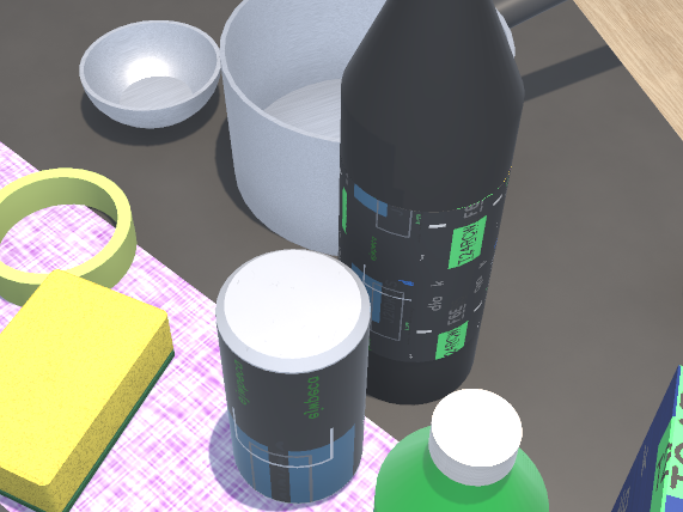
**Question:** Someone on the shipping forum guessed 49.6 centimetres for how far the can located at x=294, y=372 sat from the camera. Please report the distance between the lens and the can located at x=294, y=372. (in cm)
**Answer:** Roughly 41.3 centimetres.

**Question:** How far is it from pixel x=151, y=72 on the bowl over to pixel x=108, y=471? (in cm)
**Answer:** I'd say 30.9 centimetres.

